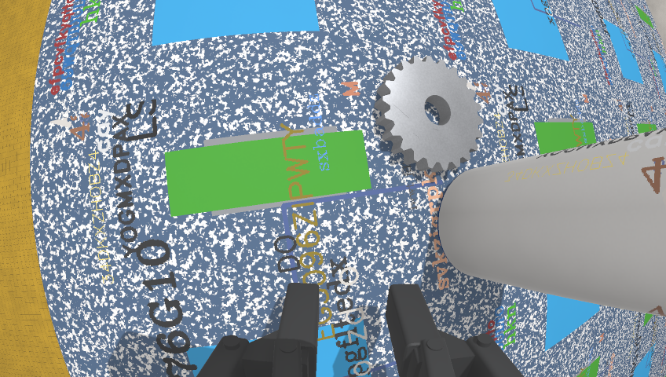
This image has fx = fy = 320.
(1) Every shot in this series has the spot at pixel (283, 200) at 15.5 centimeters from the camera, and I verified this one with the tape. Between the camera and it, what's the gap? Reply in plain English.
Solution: Based on your figure, 15.5 centimeters.
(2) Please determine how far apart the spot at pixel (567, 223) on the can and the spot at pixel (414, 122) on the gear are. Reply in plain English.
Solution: It comes to 9.6 centimeters.
